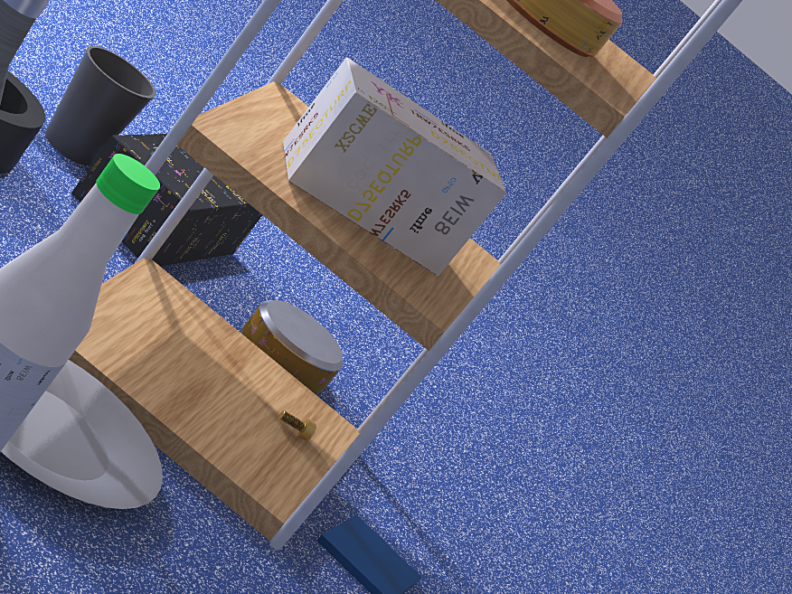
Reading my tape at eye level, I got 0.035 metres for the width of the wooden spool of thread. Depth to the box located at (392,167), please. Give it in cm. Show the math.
Physical size ≈ 9.6 cm
Endpoints: (357, 223), (431, 113)
Apparent size = sqrt((431 - 357)^2 + (223 - 113)^2) = 133 px
Focal length ≈ 1840 px
Depth = focal length * physical size / apparent size = 1840 * 9.6 / 133 = 132.8 cm
